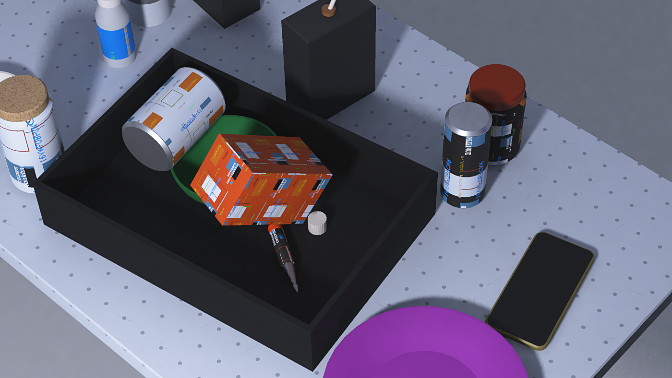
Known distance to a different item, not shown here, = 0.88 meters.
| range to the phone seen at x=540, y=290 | 1.58 meters |
